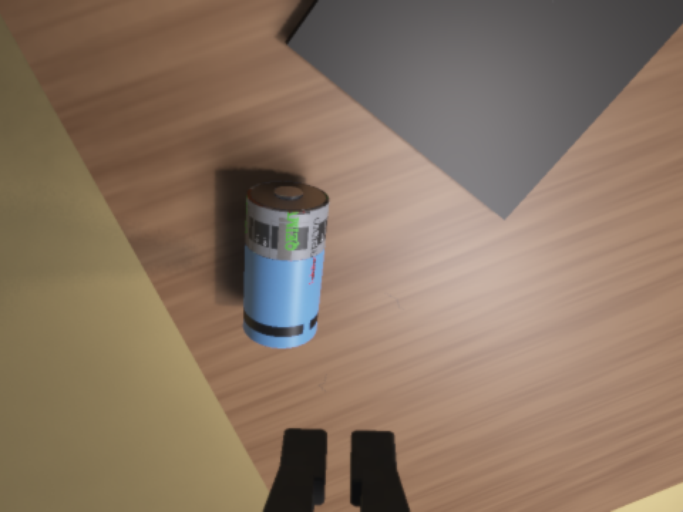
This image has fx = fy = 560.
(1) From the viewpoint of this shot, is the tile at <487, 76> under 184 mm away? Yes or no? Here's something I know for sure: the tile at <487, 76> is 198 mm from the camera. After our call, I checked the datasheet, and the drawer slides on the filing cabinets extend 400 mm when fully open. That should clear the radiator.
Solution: no
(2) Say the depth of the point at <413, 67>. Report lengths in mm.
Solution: roughly 191 mm
